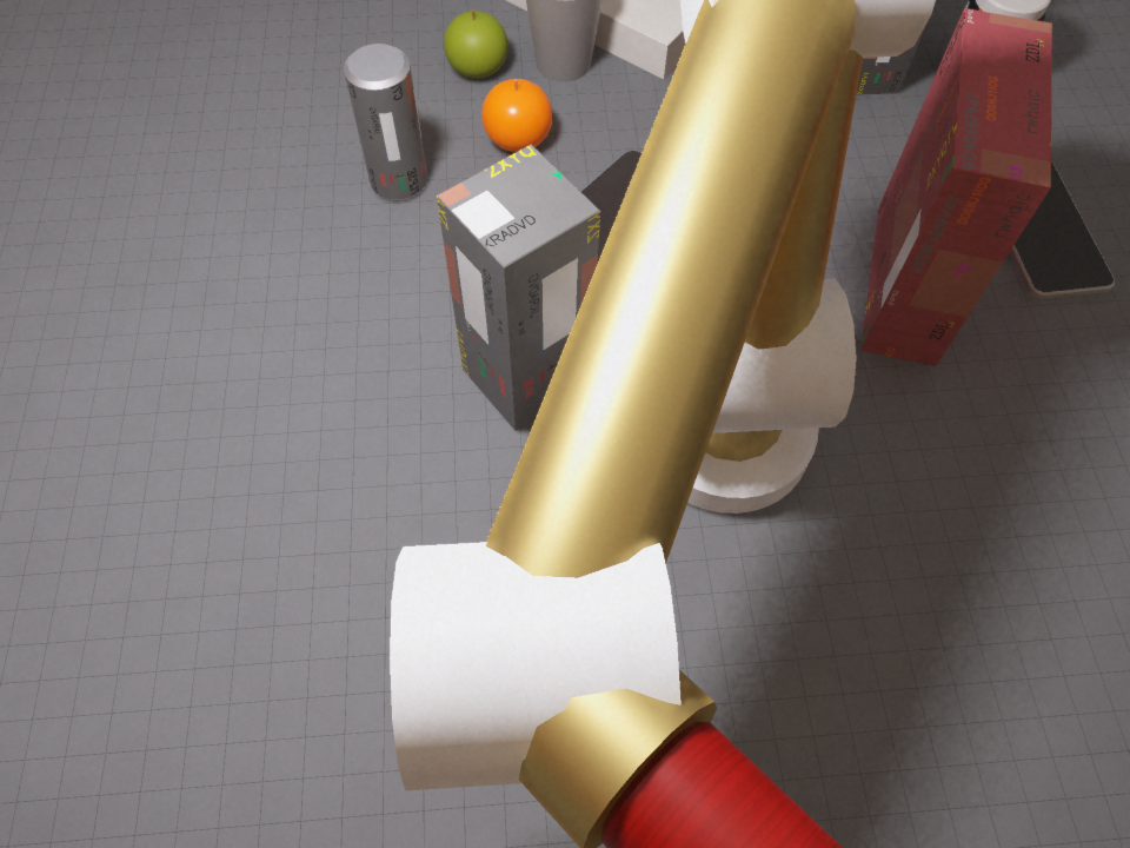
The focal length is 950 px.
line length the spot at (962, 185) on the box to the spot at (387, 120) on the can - 17.6 inches.
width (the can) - 2 inches.
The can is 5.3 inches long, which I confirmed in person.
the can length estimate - 5.3 inches.
